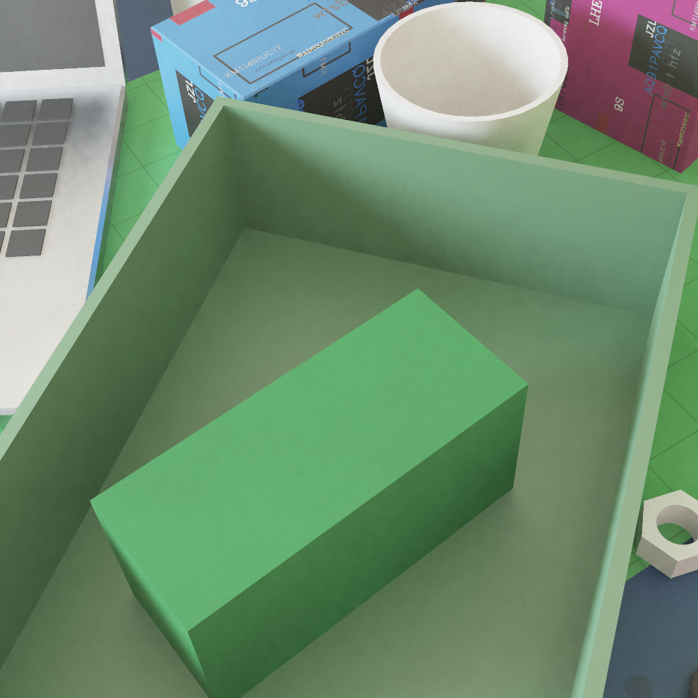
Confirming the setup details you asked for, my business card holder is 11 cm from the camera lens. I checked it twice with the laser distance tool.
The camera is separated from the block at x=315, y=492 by 33.1 cm.
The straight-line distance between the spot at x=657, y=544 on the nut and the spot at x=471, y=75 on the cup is 23.9 cm.
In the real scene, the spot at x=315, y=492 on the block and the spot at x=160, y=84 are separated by 32 cm, point to point.
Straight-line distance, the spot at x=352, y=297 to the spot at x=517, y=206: 8.5 cm.
